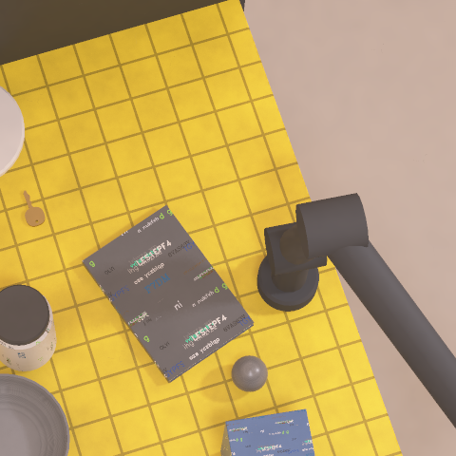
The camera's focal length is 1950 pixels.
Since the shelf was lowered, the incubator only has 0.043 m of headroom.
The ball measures 0.05 m across.
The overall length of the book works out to 0.2 m.
